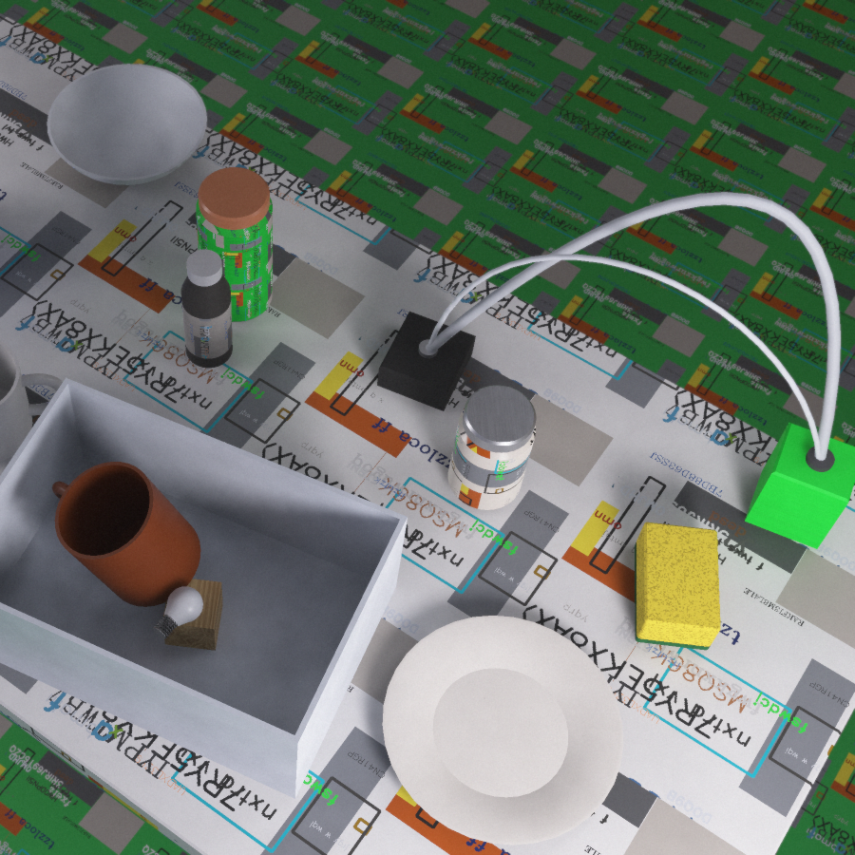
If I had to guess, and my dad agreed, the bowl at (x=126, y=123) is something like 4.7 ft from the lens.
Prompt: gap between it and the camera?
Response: 4.9 ft

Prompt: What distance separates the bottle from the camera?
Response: 4.2 ft

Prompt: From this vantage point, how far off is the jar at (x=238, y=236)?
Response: 4.1 ft

